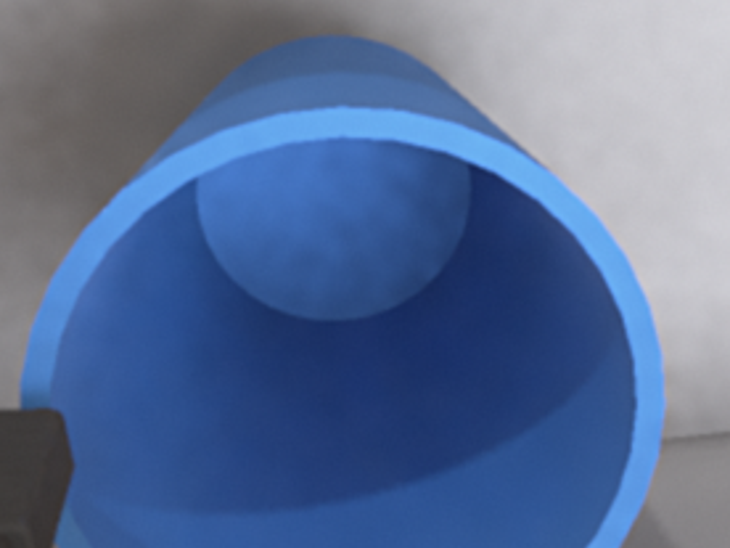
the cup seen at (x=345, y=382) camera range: 0.23 m.
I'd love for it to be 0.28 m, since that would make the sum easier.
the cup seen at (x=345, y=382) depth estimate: 0.23 m.
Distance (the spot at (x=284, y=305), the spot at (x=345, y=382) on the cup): 0.02 m.
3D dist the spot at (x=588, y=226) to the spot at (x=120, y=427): 0.06 m.
